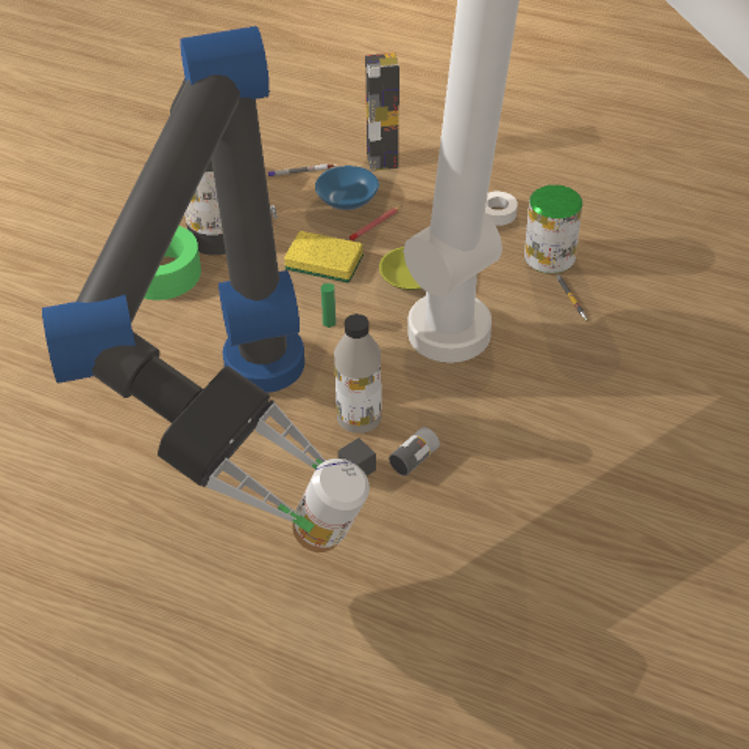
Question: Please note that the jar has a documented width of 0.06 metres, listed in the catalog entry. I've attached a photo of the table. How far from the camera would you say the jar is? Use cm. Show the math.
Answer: Actual size ≈ 6.0 cm (from the question)
Opposite edges: (304, 493), (354, 518)
Size in pixels = √((354 − 304)² + (518 − 493)²) = 56 px
Focal length ≈ 1310 px
Depth = focal length × actual size ÷ size in pixels = 1310 × 6.0 ÷ 56 = 140.4 cm
